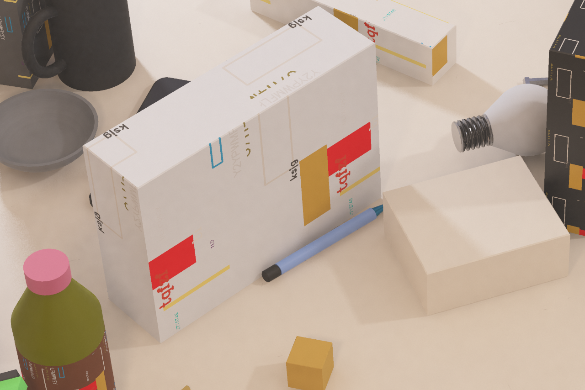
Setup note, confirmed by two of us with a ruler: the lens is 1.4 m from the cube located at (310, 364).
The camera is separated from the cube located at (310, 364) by 1.4 m.
